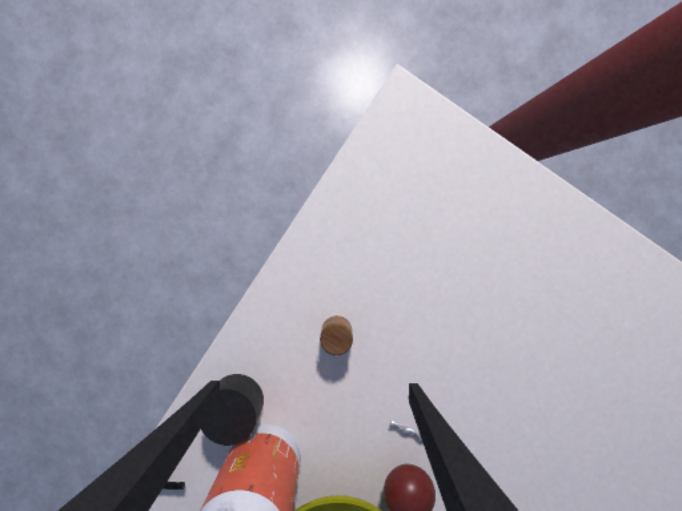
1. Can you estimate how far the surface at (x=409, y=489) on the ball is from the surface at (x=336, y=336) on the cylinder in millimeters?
125 mm
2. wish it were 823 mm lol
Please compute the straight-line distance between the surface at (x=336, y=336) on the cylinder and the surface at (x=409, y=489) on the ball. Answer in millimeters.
125 mm
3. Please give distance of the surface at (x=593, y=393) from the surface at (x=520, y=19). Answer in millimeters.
928 mm
